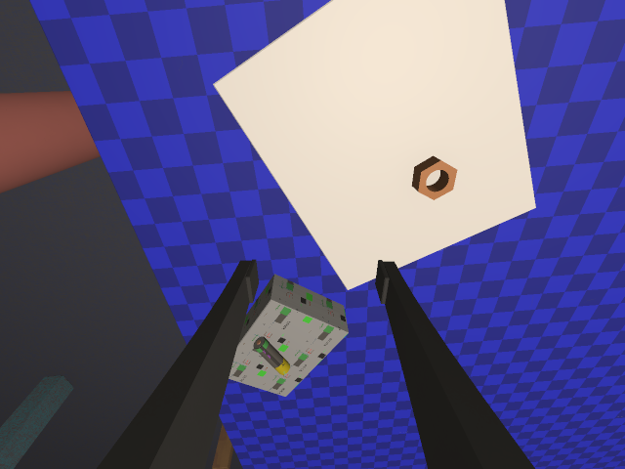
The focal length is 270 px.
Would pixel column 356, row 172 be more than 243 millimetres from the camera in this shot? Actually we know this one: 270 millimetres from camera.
yes
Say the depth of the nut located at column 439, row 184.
The depth of the nut located at column 439, row 184 is 270 millimetres.
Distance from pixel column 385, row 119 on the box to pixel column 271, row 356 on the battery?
Going straight from pixel column 271, row 356 on the battery to pixel column 385, row 119 on the box covers 323 millimetres.
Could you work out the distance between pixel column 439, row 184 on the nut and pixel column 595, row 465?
The straight-line distance between pixel column 439, row 184 on the nut and pixel column 595, row 465 is 1086 millimetres.
